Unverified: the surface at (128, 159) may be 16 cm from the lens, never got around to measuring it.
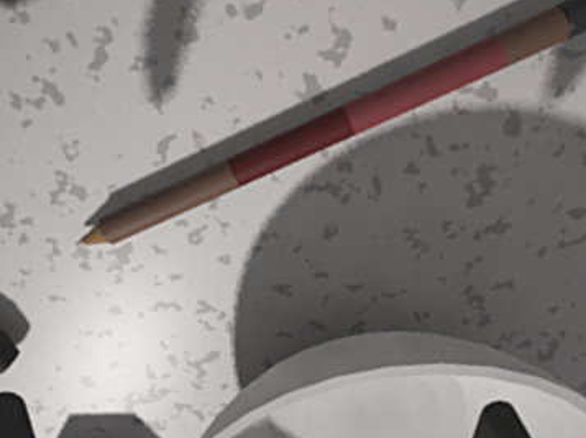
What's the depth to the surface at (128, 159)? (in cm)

around 11.8 cm

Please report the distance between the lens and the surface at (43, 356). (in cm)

around 14.5 cm

